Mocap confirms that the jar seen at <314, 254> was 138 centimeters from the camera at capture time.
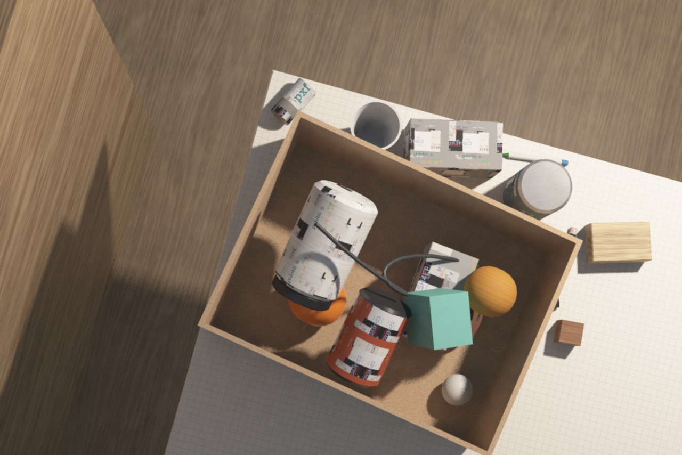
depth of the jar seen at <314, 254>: 138 centimeters
